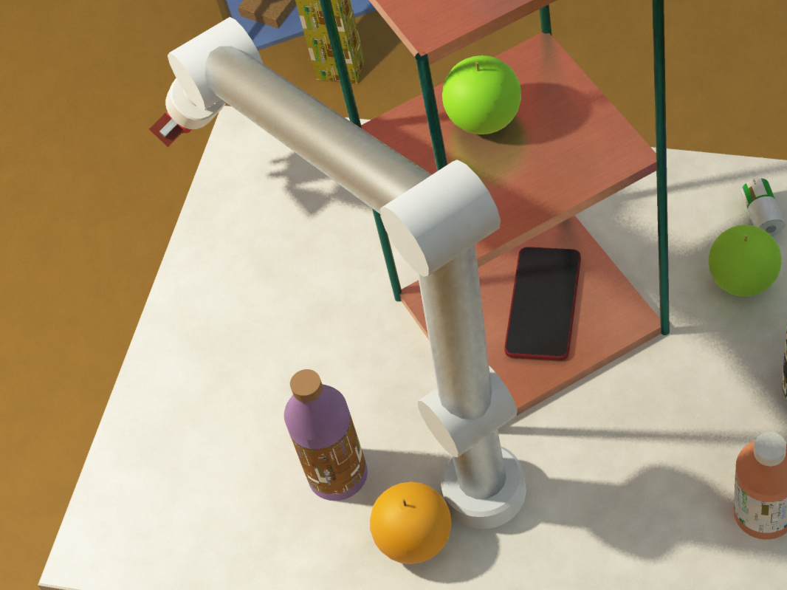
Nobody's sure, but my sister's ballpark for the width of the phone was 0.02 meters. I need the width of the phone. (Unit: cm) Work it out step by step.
Depth ≈ 184.8 cm
Edge pixels: (511, 299), (574, 307)
Apparent span = √((574 - 511)² + (307 - 299)²) = 64 px
Focal length ≈ 1680 px
Physical span = depth × apparent span / focal length = 184.8 × 64 / 1680 = 7.0 cm
